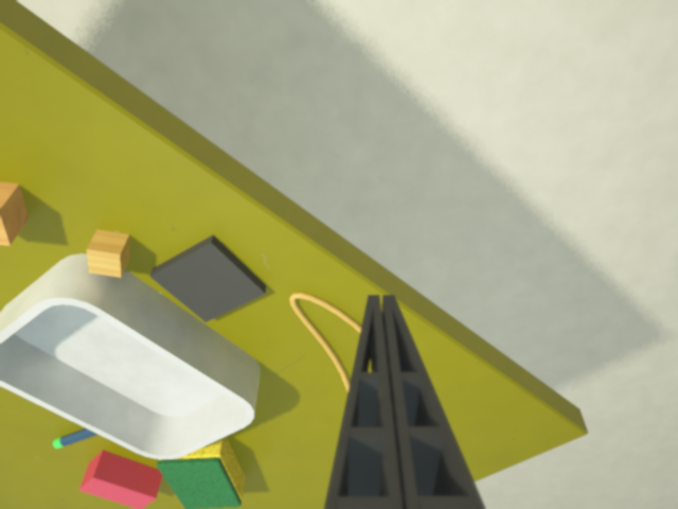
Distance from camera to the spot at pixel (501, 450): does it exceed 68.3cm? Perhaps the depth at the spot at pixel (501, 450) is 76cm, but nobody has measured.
No
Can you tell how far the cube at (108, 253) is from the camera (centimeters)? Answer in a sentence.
Its depth is about 35.6cm.
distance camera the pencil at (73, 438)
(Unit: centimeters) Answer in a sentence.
It's roughly 53cm from the lens.
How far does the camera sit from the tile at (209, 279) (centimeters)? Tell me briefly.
Around 38.7cm.
